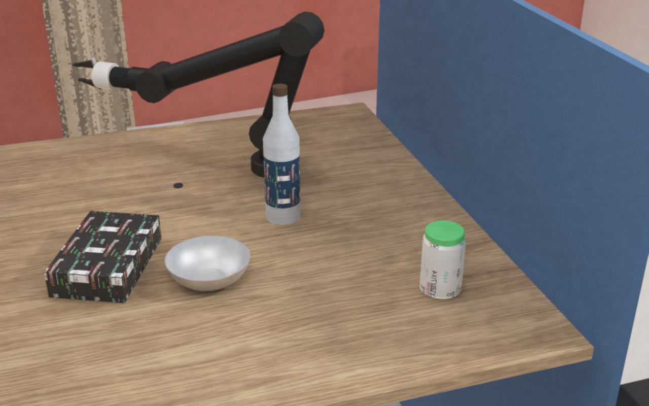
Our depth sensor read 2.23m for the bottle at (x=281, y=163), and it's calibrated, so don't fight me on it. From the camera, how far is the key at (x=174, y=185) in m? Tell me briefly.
2.51m.
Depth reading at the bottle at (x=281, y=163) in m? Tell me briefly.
2.23m.
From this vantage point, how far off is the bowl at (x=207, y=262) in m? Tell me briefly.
2.13m.
